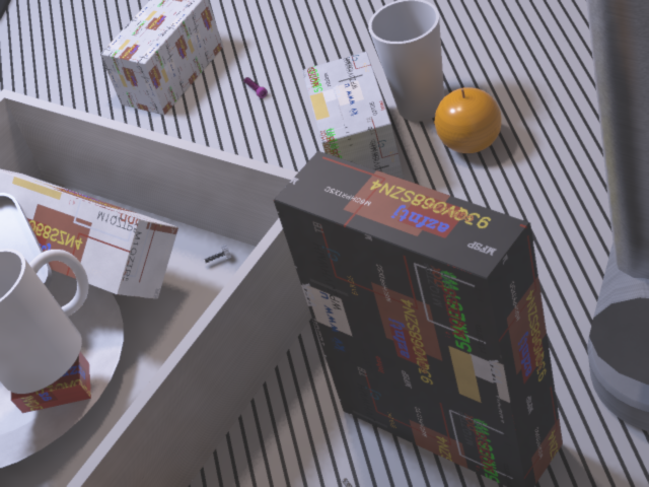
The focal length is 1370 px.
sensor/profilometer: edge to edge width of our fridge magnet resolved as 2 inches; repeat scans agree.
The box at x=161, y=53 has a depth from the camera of 59 inches.
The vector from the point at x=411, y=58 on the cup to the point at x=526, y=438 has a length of 18 inches.
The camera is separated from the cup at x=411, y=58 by 54 inches.
